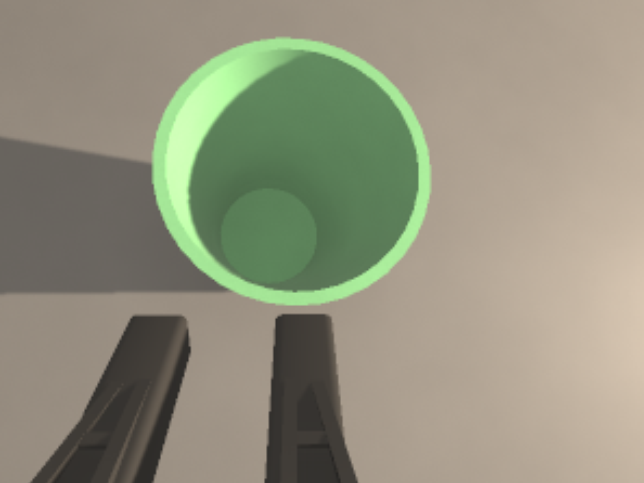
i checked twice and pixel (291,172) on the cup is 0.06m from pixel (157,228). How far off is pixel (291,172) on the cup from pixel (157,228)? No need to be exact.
0.06m

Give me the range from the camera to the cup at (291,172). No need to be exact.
It's 0.19m away.

